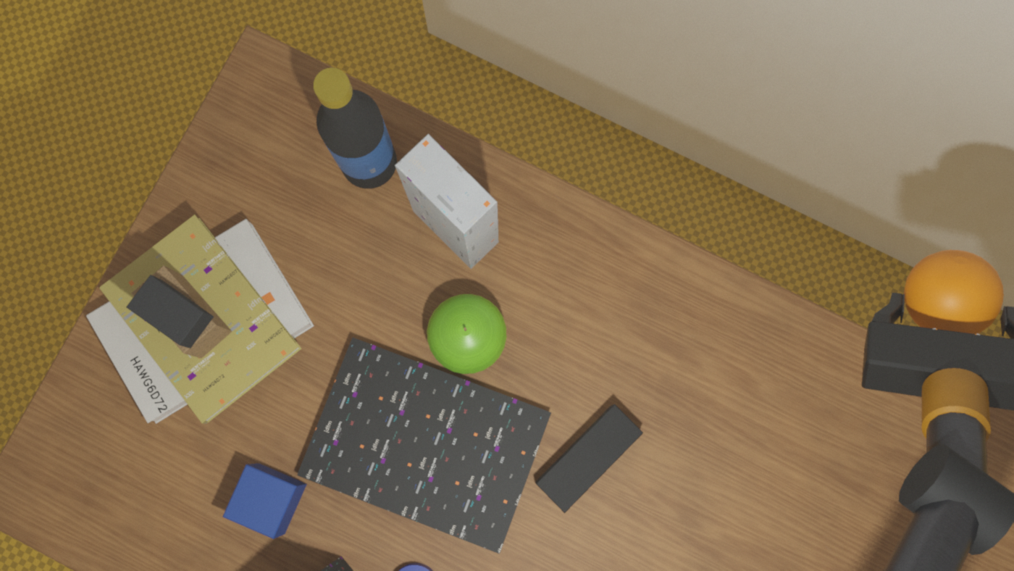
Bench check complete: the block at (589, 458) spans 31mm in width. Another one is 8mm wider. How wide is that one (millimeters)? 39
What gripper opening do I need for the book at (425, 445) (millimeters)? 109
